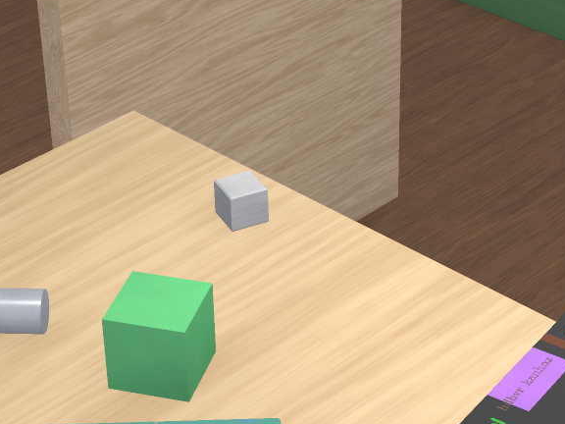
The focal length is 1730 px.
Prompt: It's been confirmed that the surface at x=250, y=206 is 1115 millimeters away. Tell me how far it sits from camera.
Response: 1115 millimeters.

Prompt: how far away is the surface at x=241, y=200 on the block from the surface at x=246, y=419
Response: ~210 millimeters.

